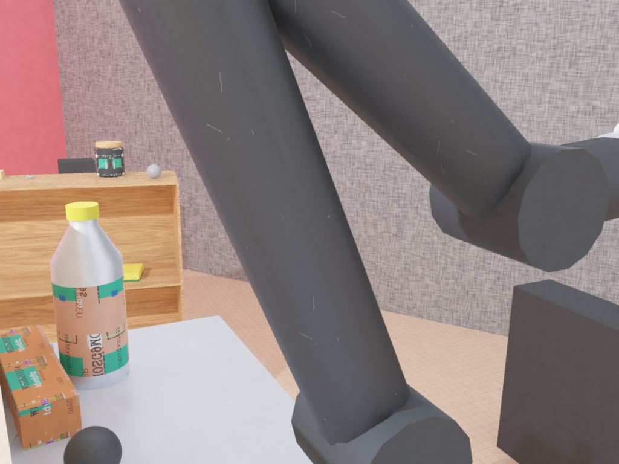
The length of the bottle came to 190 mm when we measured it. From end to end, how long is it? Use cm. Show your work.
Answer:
Actual span = 19.0 cm (given)
So the length is 19.0 cm.
